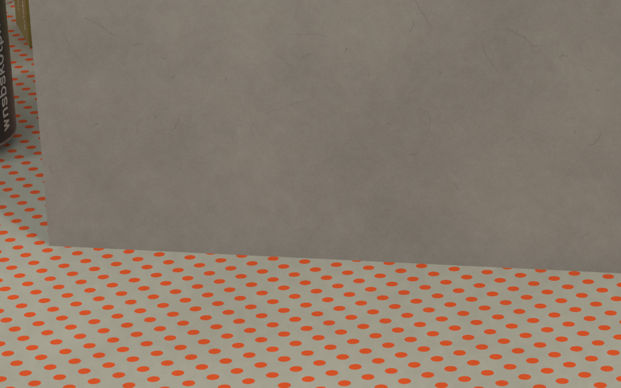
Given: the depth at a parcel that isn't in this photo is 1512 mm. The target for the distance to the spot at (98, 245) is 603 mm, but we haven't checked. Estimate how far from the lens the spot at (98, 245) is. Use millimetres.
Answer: 743 mm
